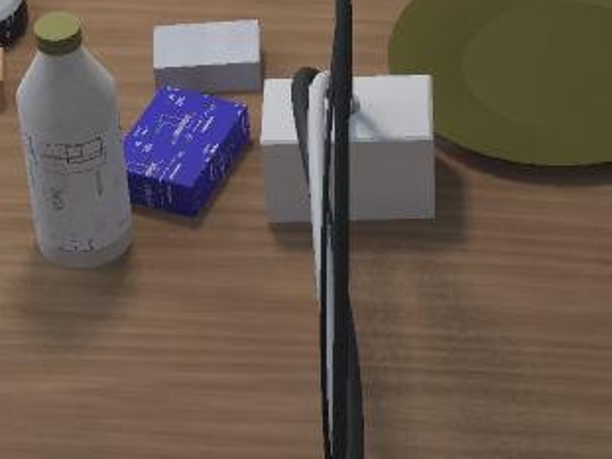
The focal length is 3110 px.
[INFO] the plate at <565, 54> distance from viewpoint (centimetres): 225
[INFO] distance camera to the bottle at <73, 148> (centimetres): 203
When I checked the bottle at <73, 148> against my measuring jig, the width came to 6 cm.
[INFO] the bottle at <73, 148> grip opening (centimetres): 6
